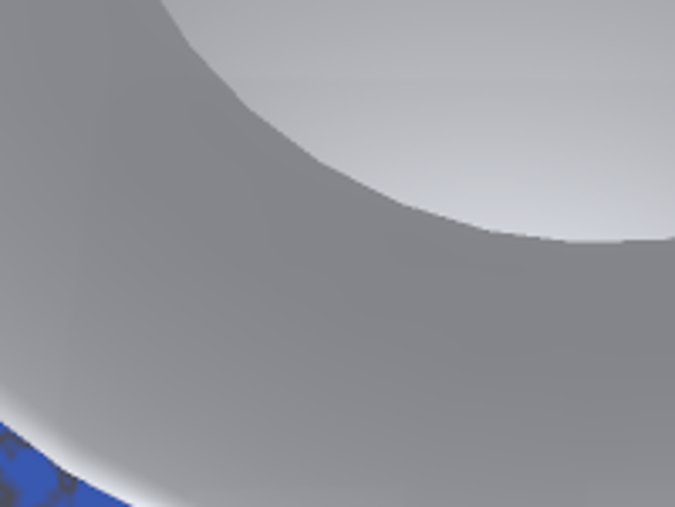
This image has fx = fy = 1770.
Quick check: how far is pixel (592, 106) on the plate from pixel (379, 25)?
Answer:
2.5 cm
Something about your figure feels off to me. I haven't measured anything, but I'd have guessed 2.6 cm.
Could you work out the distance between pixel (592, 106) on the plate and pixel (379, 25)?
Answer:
2.5 cm
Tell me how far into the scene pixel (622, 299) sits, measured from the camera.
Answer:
18.2 cm
